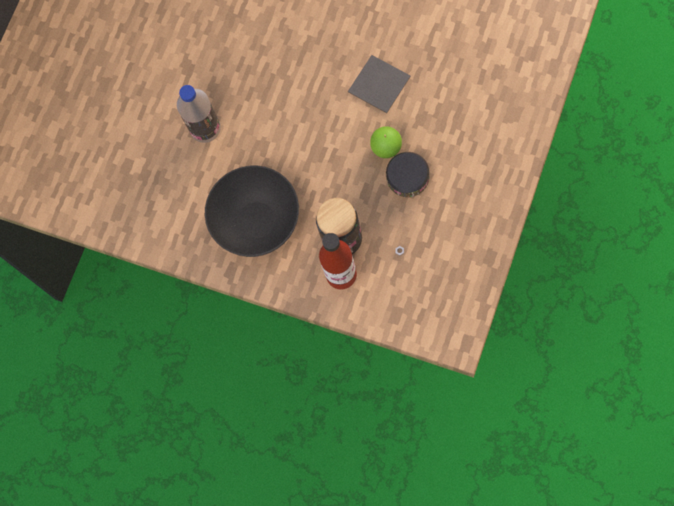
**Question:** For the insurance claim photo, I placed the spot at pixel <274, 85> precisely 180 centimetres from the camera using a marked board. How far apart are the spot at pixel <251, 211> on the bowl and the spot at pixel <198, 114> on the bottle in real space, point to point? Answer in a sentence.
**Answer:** Measured in 3D, the distance from the spot at pixel <251, 211> on the bowl to the spot at pixel <198, 114> on the bottle is 16 centimetres.

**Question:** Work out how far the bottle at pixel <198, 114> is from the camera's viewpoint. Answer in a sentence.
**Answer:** Relative to the camera, the bottle at pixel <198, 114> sits at a depth of 169 centimetres.

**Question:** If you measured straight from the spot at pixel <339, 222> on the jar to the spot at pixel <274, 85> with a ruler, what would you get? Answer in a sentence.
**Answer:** Measured in 3D, the distance from the spot at pixel <339, 222> on the jar to the spot at pixel <274, 85> is 29 centimetres.

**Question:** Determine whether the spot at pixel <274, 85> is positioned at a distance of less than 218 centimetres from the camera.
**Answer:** Yes

